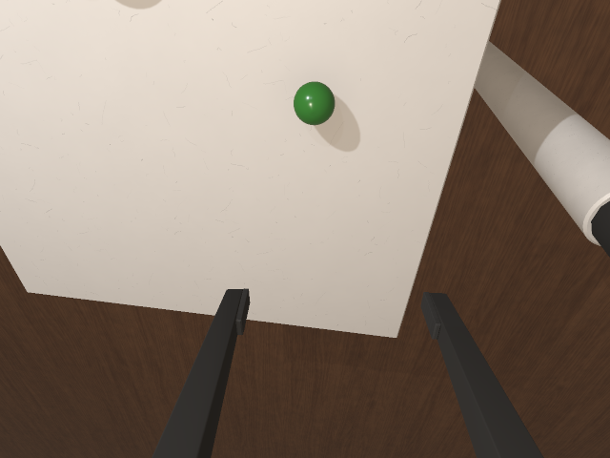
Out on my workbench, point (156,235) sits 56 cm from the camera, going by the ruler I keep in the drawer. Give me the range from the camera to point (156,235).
According to the information above, 56 cm.
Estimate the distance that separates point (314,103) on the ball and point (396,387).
It comes to 228.5 cm.
